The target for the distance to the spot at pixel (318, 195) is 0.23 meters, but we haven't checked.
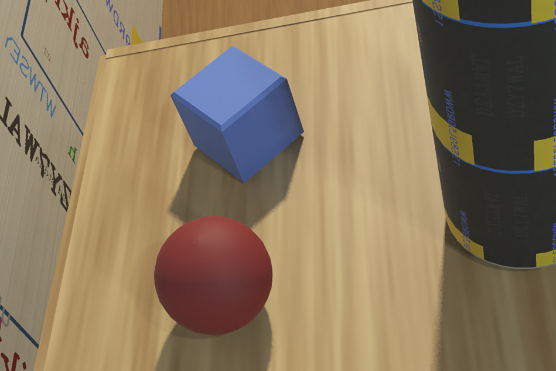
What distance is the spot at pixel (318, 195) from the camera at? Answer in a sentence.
The spot at pixel (318, 195) has a depth from the camera of 0.323 meters.
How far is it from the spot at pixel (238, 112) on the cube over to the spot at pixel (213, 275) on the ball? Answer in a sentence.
Measured in 3D, the distance from the spot at pixel (238, 112) on the cube to the spot at pixel (213, 275) on the ball is 0.073 meters.
